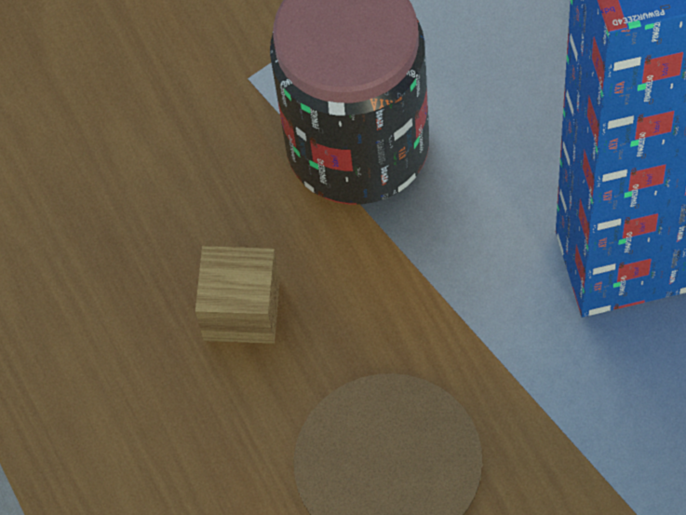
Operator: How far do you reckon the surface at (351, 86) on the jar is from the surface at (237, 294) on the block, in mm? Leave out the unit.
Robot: 133
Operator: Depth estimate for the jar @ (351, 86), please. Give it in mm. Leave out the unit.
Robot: 1123
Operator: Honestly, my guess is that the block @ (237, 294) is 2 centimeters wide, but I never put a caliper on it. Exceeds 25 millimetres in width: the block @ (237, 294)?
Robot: Yes
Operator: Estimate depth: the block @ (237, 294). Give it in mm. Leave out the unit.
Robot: 1169
